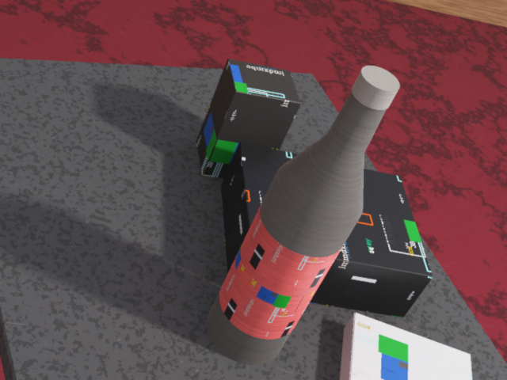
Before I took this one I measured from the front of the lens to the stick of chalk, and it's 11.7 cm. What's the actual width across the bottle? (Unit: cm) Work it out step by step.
Distance from the camera ≈ 64.1 cm
Edge pixels: (266, 193), (349, 234)
Apparent size = sqrt((349 - 266)^2 + (234 - 193)^2) = 93 px
Focal length ≈ 800 px
Actual size = distance from the camera * apparent size / focal length = 64.1 * 93 / 800 = 7.5 cm
